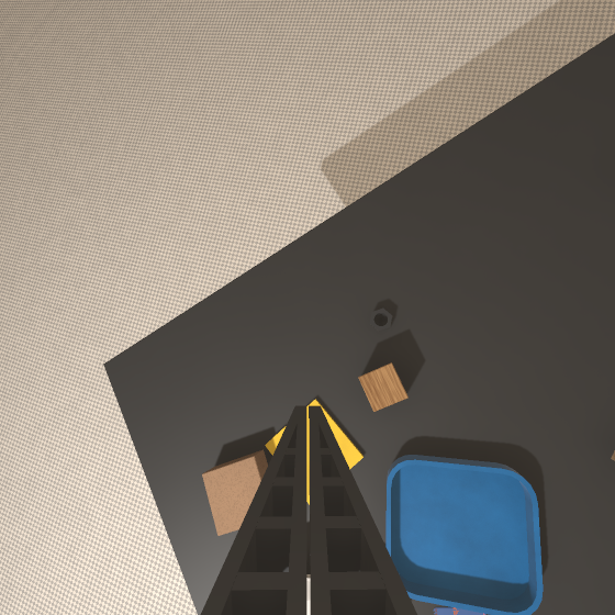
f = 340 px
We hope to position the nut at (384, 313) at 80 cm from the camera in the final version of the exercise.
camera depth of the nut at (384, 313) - 43.4 cm
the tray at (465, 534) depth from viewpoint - 38.5 cm
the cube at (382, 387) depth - 39.3 cm
